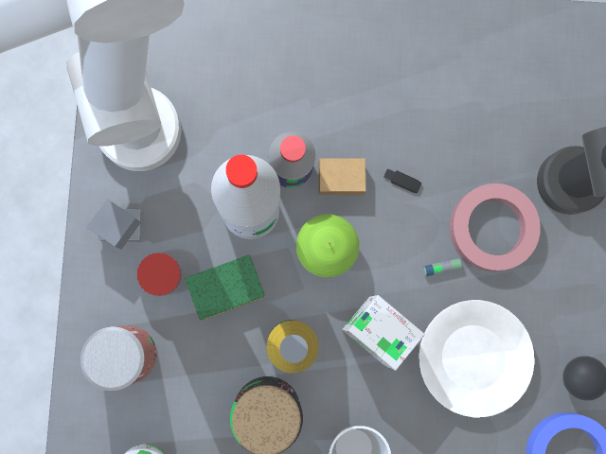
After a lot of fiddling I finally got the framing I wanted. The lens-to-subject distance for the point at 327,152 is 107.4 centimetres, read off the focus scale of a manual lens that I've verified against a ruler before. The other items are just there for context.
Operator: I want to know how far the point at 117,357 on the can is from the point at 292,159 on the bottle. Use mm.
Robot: 307 millimetres.
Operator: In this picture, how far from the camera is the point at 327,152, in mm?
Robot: 1074 millimetres.
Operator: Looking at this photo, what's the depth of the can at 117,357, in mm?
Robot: 926 millimetres.
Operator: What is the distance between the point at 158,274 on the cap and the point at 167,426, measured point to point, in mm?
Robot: 195 millimetres.
